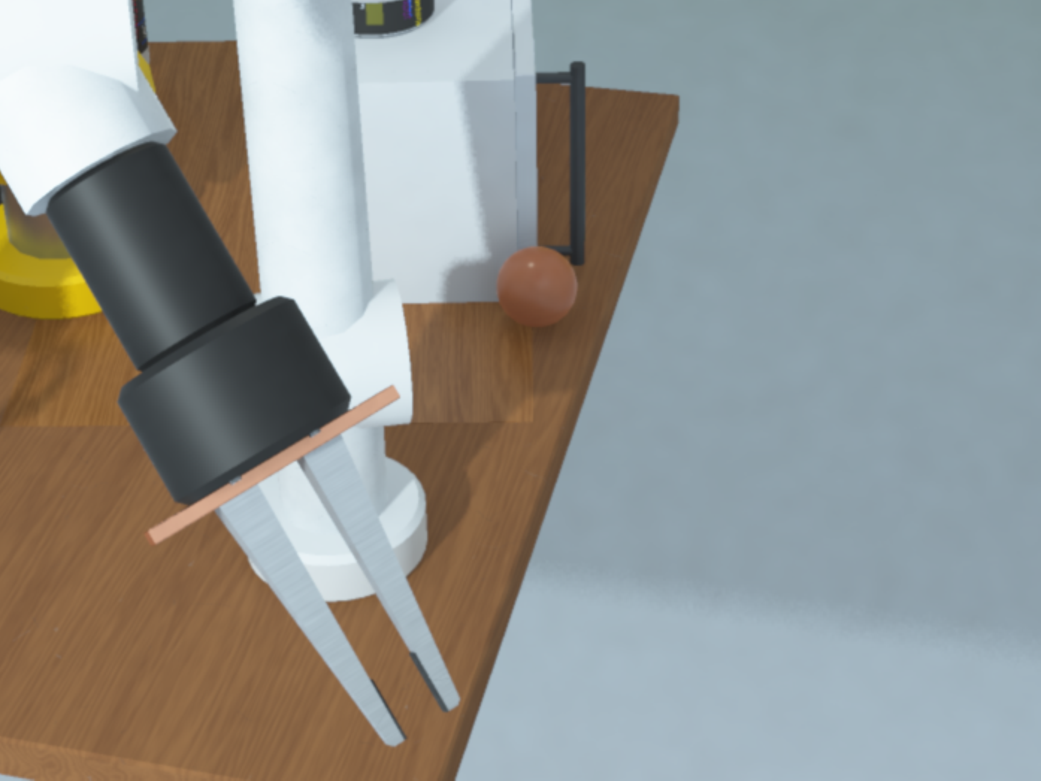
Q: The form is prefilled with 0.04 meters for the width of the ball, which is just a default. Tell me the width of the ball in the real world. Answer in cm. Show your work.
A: Depth ≈ 144.9 cm
Opposite edges: (496, 286), (575, 286)
Size in pixels = 575 − 496 = 79 px
Focal length ≈ 2090 px
True size = depth × size in pixels / focal length = 144.9 × 79 / 2090 = 5.5 cm
